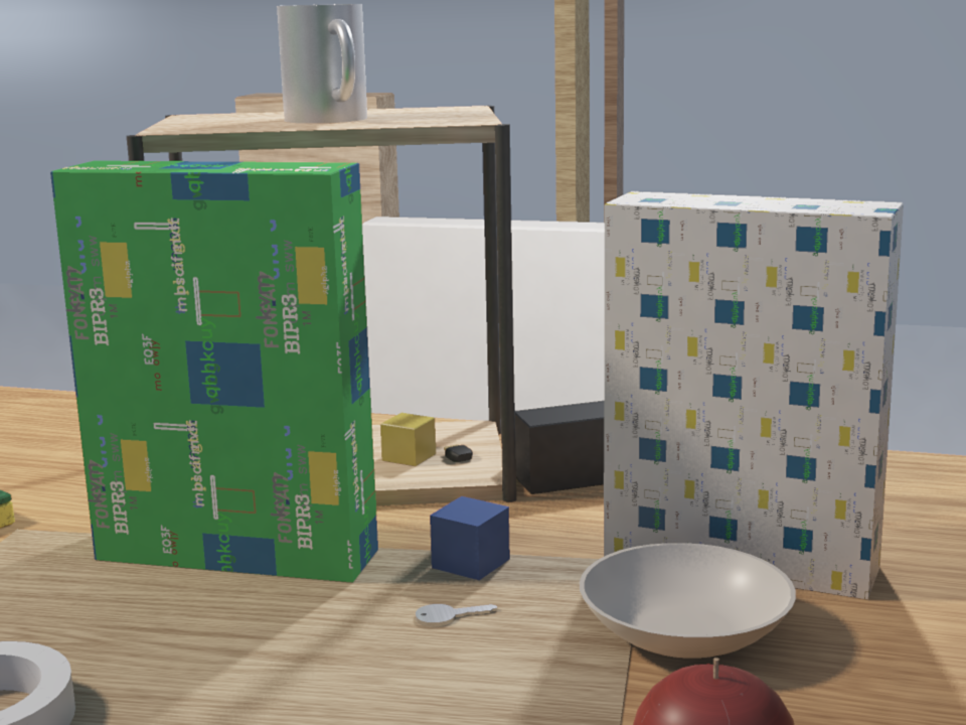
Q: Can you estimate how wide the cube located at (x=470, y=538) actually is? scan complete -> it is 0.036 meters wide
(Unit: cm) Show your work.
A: Physical span = 3.6 cm (given)
So the width is 3.6 cm.
